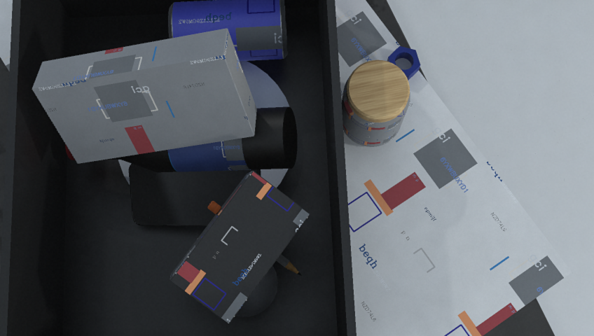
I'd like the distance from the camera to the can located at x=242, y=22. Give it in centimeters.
About 85.4 cm.

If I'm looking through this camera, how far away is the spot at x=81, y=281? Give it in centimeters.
About 86.8 cm.

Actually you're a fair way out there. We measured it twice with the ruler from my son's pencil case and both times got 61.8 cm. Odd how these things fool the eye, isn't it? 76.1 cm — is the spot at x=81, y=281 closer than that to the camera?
Yes.

